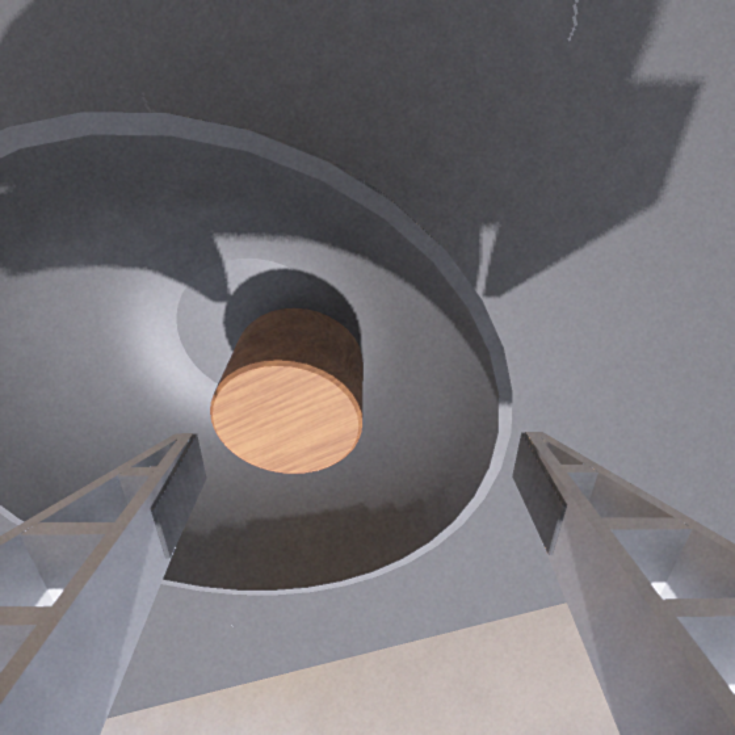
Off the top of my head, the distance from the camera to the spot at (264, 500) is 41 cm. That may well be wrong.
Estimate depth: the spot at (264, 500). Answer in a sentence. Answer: Along the camera's viewing axis, the spot at (264, 500) is 16.4 cm out.
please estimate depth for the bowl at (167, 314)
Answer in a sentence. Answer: Seen from the camera, the bowl at (167, 314) lies at a depth of 14.3 cm.
